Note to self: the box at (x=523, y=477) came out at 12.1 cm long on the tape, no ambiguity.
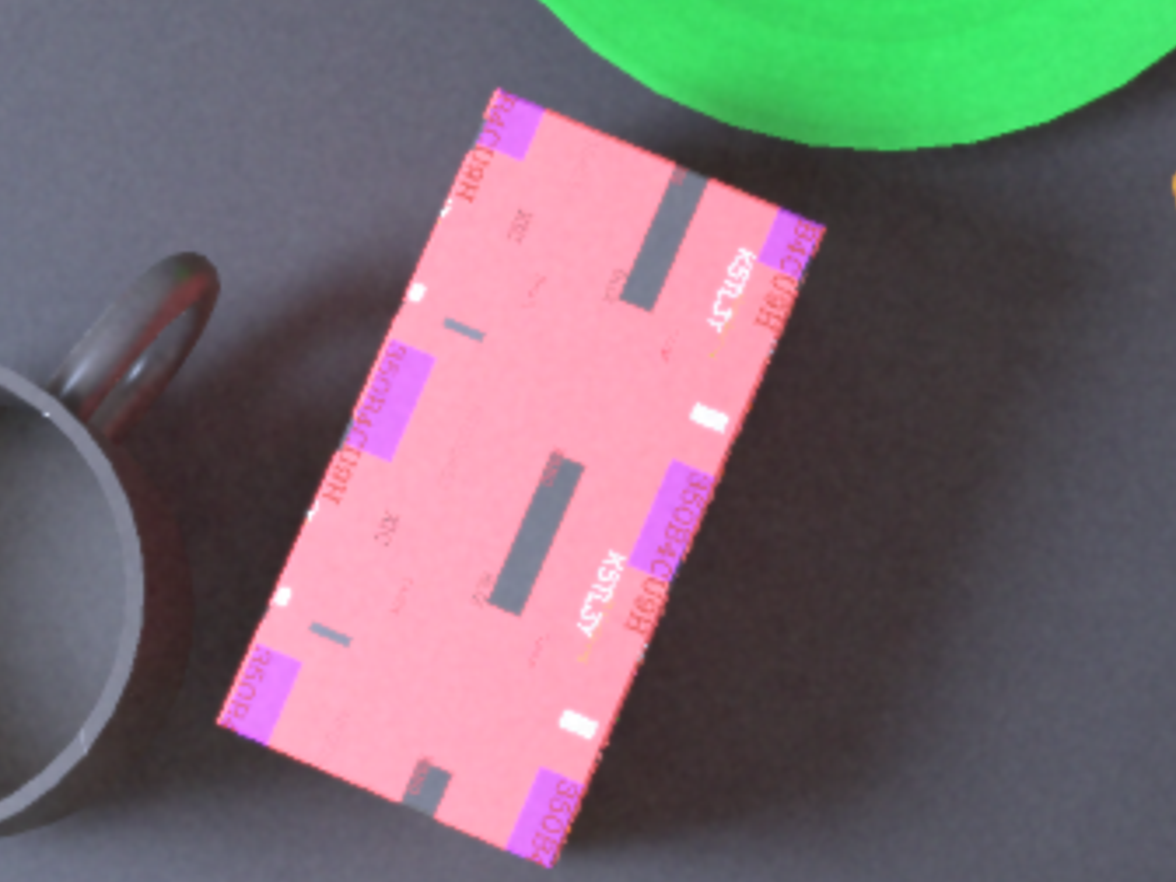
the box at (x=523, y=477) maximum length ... 12.1 cm.
